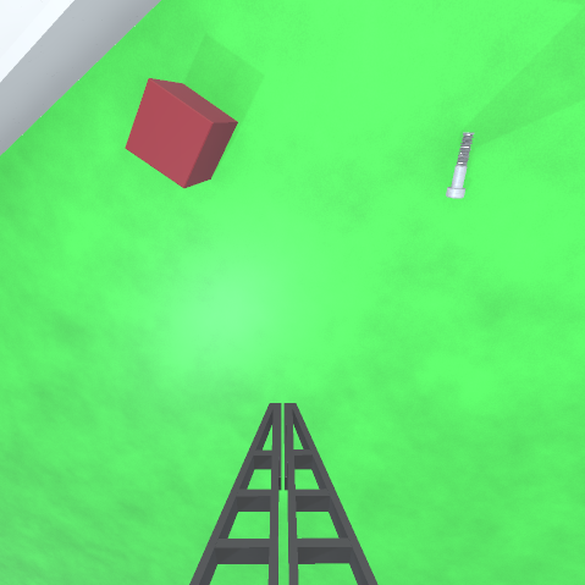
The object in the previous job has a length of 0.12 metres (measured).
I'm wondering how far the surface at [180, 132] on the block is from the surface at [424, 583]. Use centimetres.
43.2 centimetres.
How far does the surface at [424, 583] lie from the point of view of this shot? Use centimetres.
35.9 centimetres.
